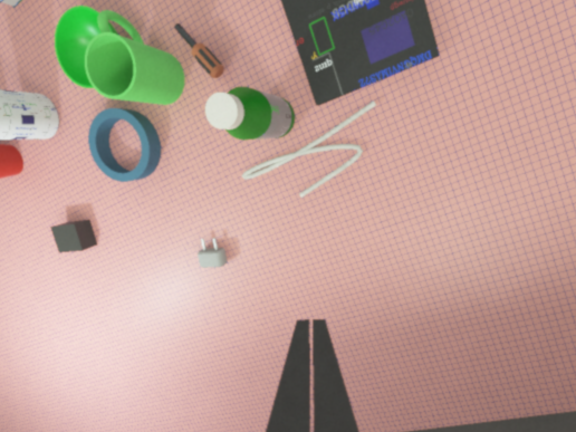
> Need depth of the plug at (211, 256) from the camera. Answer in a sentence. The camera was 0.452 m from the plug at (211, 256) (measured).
The camera sees the plug at (211, 256) at a depth of 0.452 m.
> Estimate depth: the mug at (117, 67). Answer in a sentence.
The camera depth at the mug at (117, 67) is 0.396 m.
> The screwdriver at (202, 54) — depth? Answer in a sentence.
Measured from the camera, the screwdriver at (202, 54) is 0.383 m away.
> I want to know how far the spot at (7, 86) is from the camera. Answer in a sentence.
Relative to the camera, the spot at (7, 86) sits at a depth of 0.511 m.
